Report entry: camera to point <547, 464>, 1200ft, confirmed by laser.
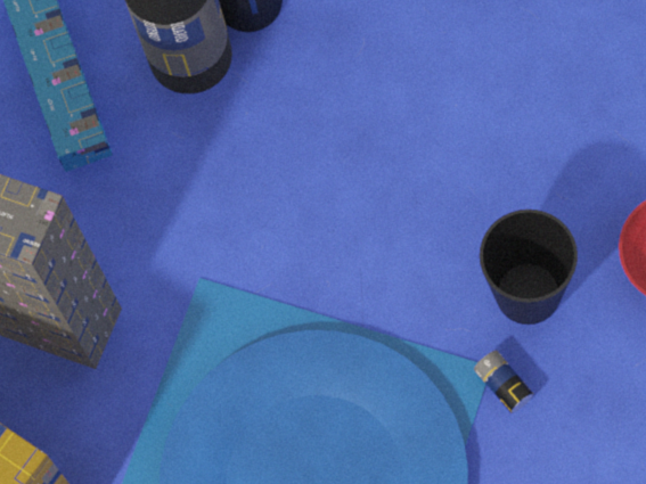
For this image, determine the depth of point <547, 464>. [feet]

1200ft can't be right. It looks like about 6.6ft.

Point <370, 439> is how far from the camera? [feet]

Estimated at 6.7ft.

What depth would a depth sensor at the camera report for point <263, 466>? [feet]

6.7ft, roughly.

